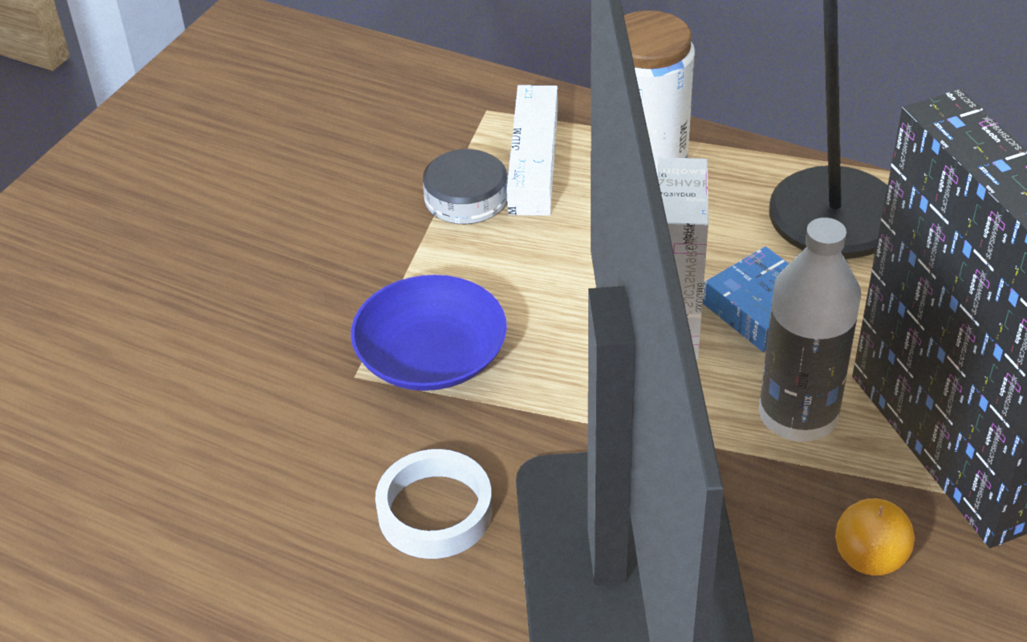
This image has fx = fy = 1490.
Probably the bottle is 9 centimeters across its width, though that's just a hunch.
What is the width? 7 centimeters
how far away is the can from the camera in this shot 148 centimeters
